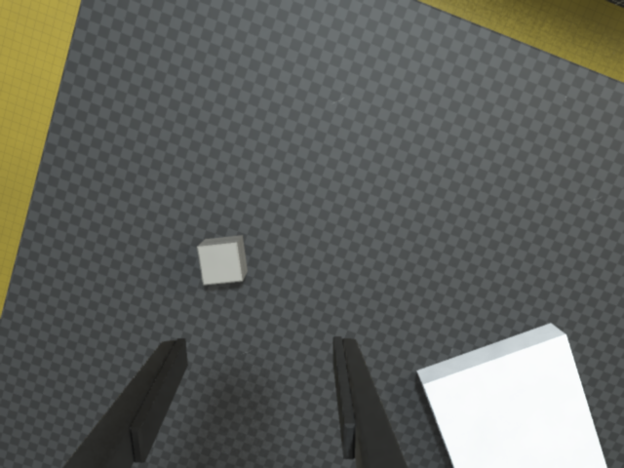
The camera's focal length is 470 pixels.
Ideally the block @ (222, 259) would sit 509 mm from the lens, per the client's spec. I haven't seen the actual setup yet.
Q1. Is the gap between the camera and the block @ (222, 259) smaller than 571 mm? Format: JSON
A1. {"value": true}

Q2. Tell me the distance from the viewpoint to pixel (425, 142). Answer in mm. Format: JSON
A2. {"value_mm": 371}

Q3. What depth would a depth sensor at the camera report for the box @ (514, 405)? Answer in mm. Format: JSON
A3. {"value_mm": 385}

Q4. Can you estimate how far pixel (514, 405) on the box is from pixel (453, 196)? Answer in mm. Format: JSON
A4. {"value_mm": 177}

